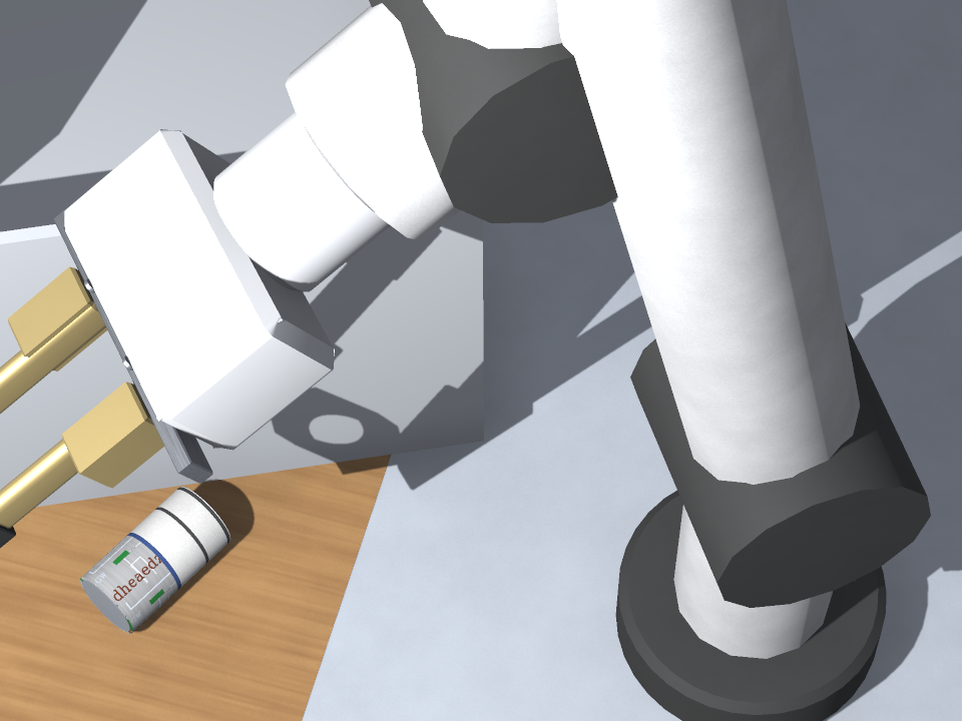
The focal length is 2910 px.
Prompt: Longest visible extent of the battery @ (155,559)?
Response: Around 0.07m, longest side.

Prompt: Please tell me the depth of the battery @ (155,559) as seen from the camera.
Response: Approximately 1.26m.

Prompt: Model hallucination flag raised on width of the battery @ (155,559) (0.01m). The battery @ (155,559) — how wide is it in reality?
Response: Maybe 0.03m.

